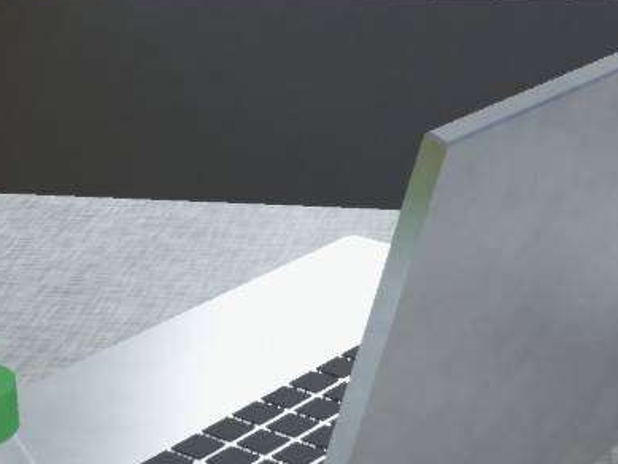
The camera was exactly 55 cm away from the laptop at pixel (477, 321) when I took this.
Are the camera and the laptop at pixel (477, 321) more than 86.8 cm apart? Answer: No.
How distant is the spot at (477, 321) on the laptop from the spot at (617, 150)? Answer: 7.5 cm.
